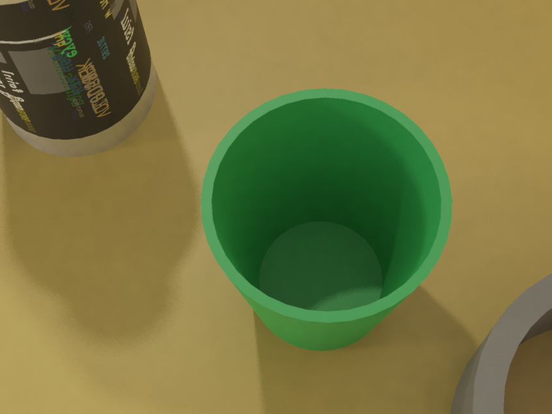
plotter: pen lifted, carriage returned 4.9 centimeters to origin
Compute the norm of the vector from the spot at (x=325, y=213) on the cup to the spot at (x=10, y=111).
11.2 centimeters
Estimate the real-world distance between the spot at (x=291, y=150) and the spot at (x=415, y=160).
4.1 centimeters
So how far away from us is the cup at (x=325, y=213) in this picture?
34.5 centimeters
